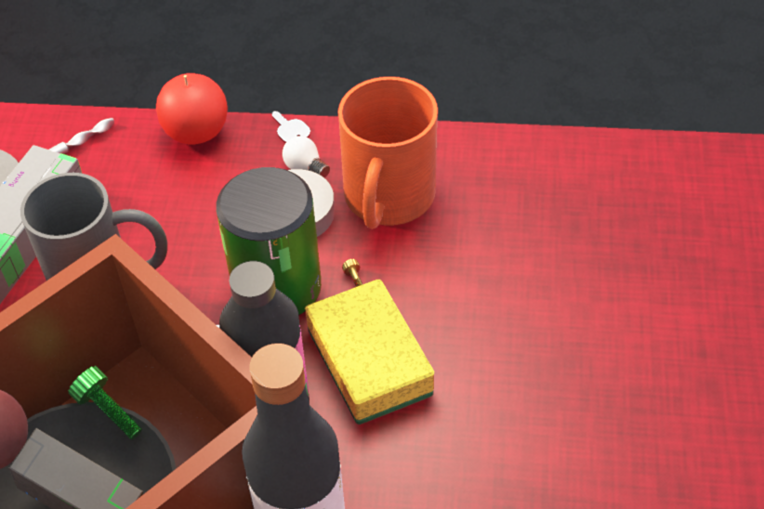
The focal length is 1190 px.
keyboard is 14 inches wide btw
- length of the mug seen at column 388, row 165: 5 inches
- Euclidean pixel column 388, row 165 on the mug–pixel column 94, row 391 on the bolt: 12 inches
